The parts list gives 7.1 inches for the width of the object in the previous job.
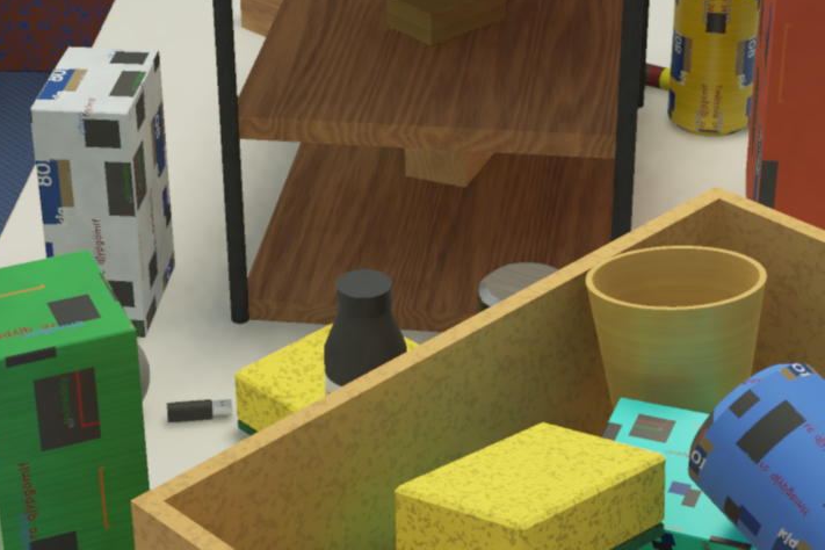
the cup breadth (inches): 3
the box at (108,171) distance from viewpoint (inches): 49.4
